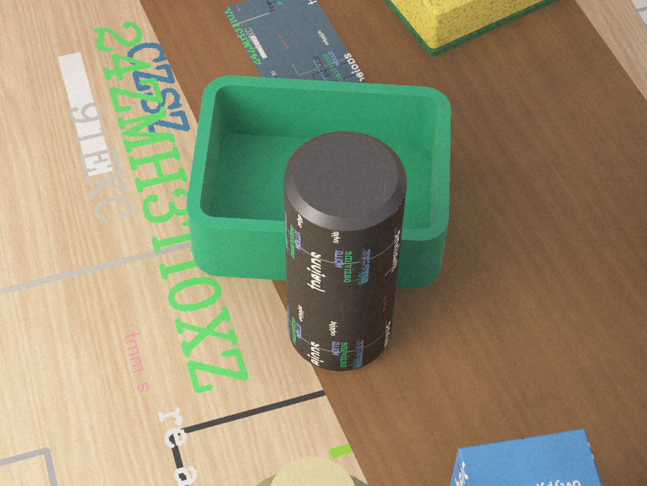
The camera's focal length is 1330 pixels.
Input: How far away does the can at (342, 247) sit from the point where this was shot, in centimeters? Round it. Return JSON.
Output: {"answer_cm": 57}
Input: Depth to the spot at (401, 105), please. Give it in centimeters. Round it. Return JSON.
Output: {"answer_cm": 71}
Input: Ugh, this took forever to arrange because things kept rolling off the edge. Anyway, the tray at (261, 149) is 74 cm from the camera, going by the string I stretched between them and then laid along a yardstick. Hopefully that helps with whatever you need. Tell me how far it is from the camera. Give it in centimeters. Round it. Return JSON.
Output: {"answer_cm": 74}
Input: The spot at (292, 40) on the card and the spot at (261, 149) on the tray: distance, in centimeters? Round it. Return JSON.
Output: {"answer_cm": 8}
